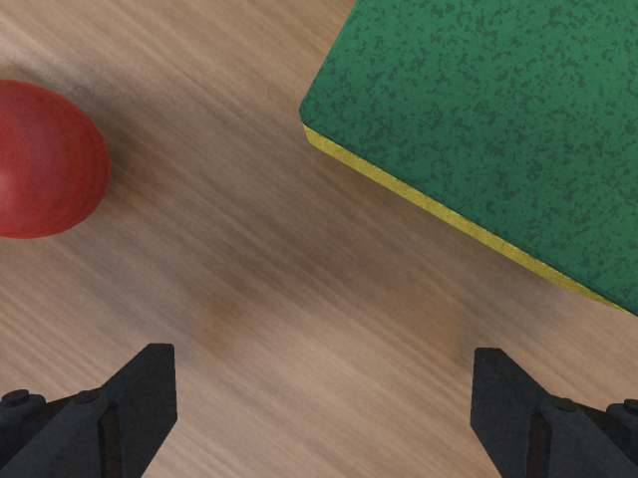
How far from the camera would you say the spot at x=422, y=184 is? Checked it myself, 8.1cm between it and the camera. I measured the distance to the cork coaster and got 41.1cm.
8.1cm
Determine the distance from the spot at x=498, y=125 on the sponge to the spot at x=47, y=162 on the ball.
9.9cm
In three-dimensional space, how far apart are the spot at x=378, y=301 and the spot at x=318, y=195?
3.8cm
